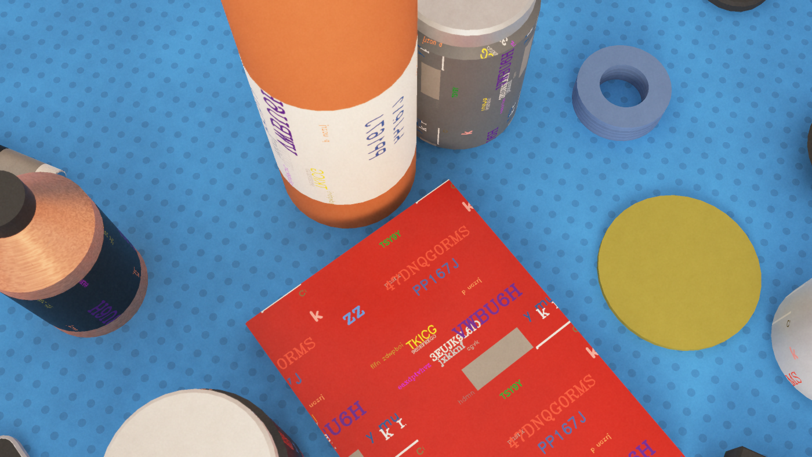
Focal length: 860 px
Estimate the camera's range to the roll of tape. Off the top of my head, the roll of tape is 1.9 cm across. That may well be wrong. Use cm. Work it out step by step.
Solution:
True size: about 6.1 cm
Opposite edges: (576, 78), (666, 108)
Size in the image = sqrt((666 - 576)^2 + (108 - 78)^2) = 95 px
Depth = focal length * true size / size in the image = 860 * 6.1 / 95 = 55.2 cm
